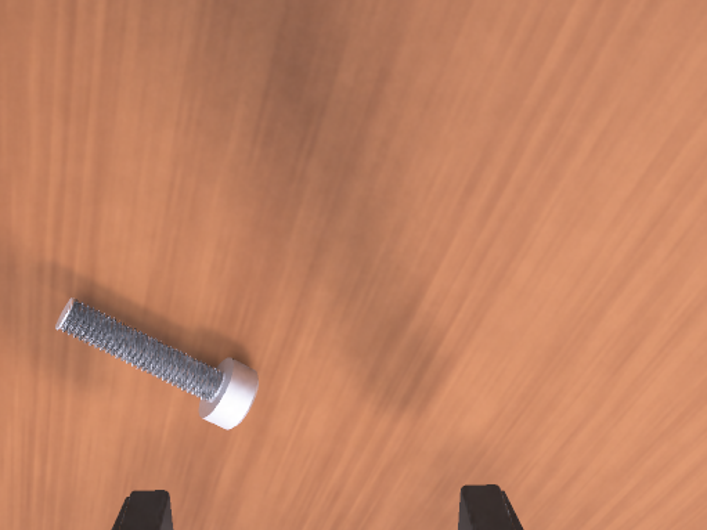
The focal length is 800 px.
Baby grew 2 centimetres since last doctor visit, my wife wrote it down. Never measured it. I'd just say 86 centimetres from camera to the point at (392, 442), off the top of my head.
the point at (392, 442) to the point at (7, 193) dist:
8 centimetres.
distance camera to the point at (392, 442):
15 centimetres.
